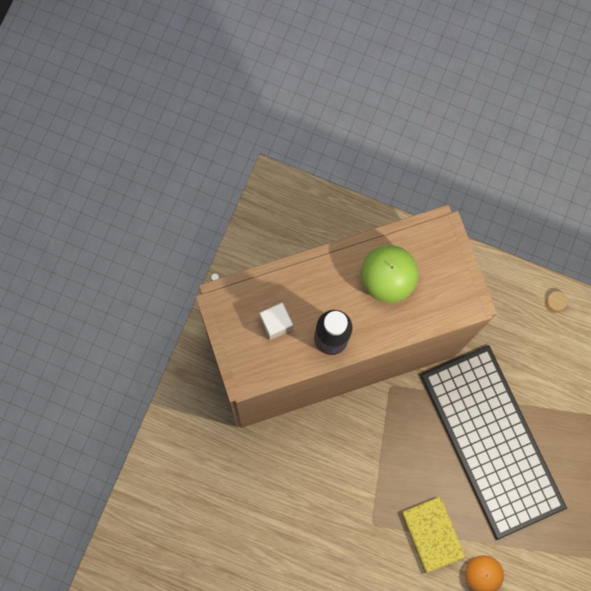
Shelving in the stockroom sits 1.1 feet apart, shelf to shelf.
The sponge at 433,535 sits 6.7 feet from the camera.
